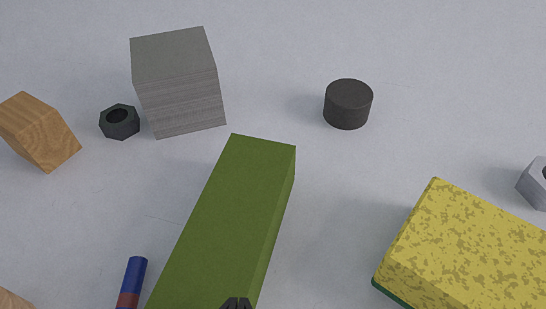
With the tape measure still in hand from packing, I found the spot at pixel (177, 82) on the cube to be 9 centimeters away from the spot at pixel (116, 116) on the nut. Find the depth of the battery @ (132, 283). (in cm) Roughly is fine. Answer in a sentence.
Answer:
It's 22 centimeters away.
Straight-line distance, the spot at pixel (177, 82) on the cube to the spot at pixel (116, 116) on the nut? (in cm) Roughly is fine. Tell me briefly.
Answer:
Based on your figure, 9 centimeters.
